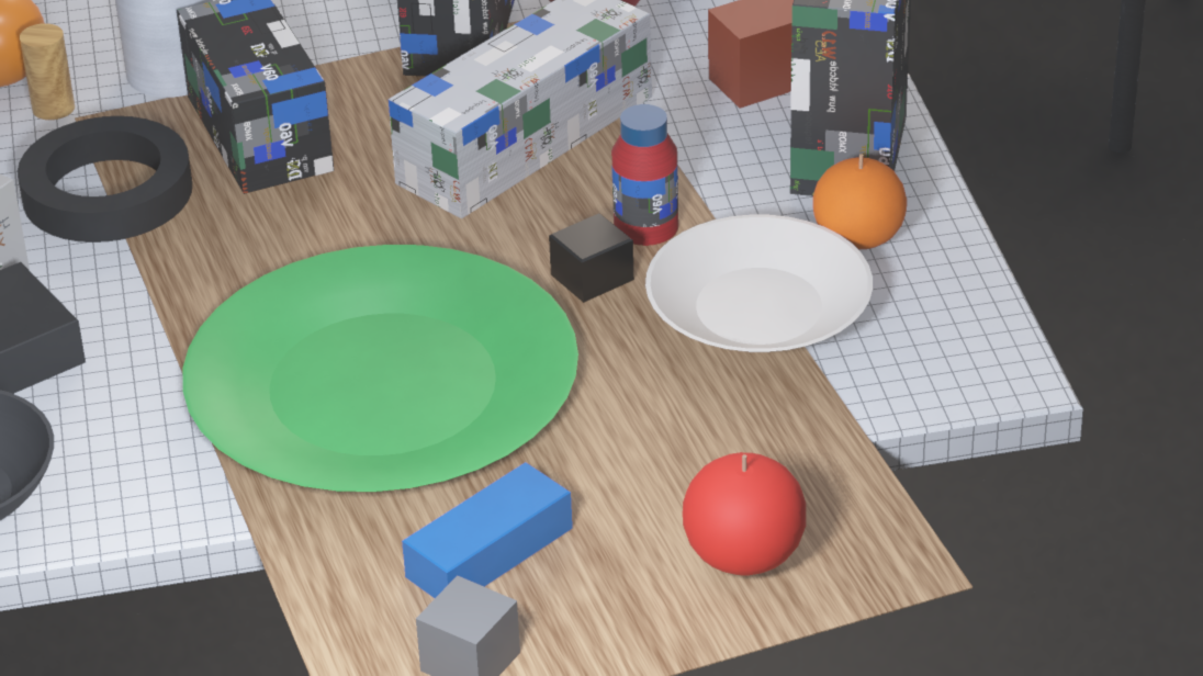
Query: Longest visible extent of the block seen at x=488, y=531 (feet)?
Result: 0.3
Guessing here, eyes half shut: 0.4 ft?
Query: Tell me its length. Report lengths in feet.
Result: 0.3
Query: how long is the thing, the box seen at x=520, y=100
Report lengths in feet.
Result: 0.7
